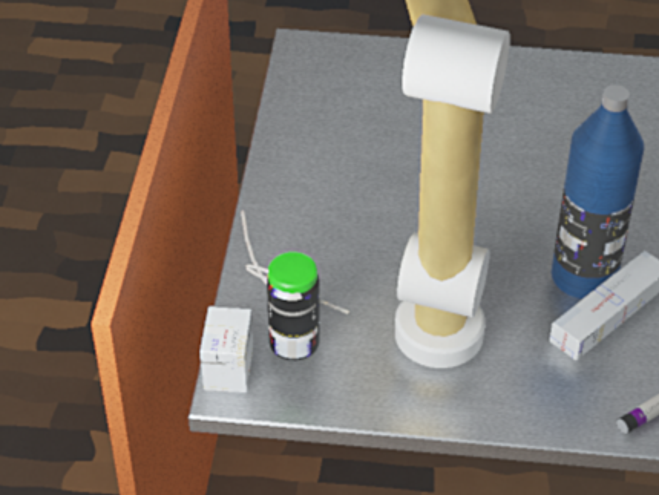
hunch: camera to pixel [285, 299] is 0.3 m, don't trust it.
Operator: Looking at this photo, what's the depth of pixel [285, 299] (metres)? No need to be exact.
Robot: ~1.8 m
